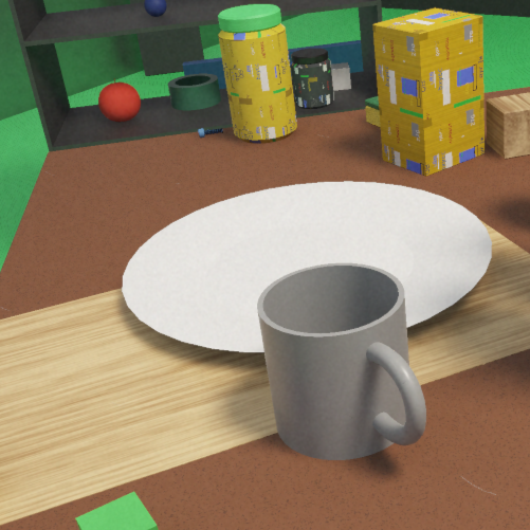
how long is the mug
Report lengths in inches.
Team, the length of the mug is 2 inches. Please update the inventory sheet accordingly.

2 inches

